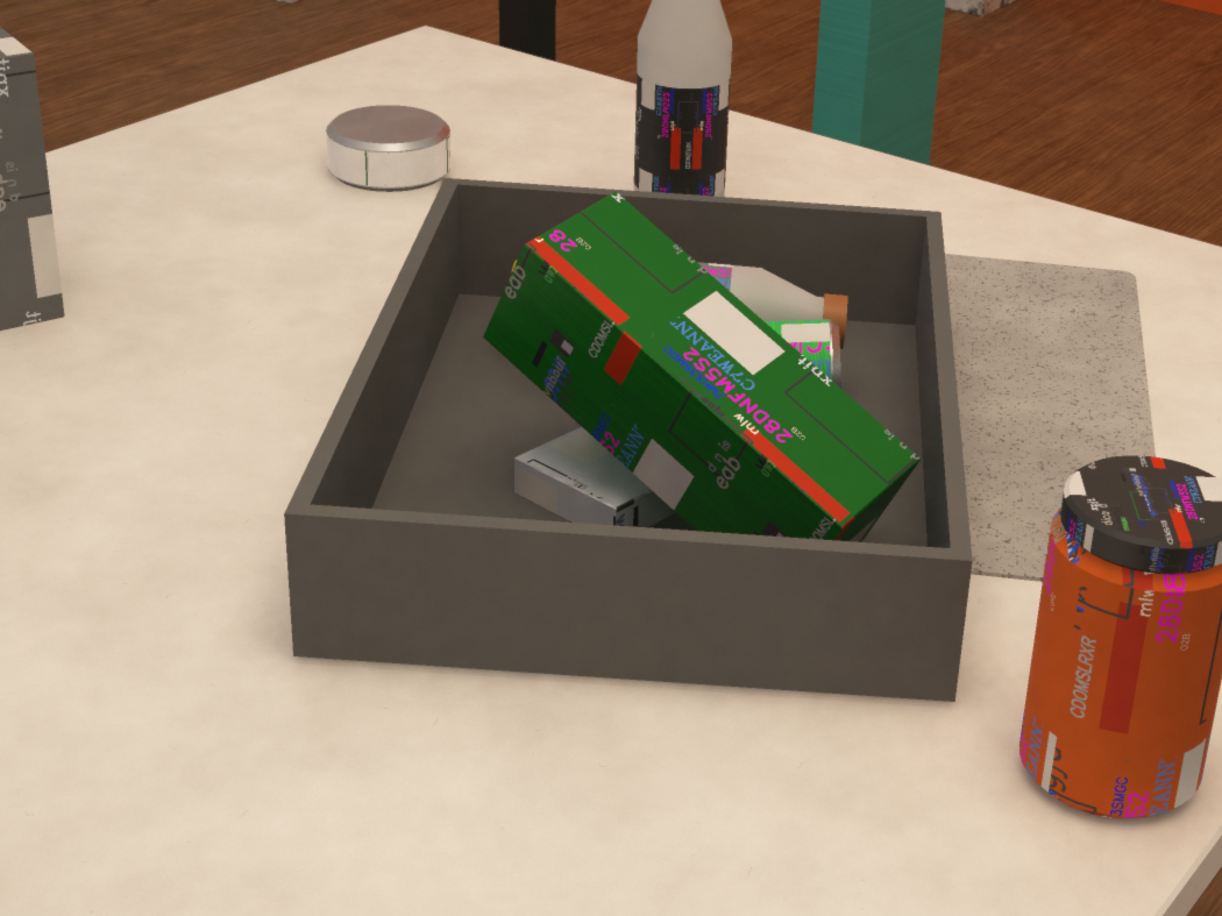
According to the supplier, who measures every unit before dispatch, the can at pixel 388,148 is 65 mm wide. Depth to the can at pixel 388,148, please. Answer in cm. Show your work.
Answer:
Real size = 6.5 cm (as stated)
Edges: (327, 148), (449, 148)
Apparent size = 449 − 327 = 122 px
Focal length ≈ 2080 px
Distance = focal length × real size / apparent size = 2080 × 6.5 / 122 = 110.8 cm
